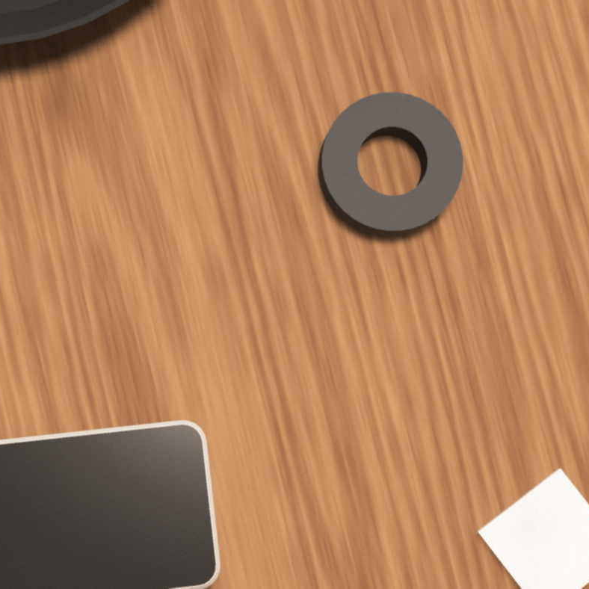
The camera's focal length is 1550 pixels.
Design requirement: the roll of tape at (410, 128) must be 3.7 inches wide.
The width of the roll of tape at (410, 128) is 2.7 inches.
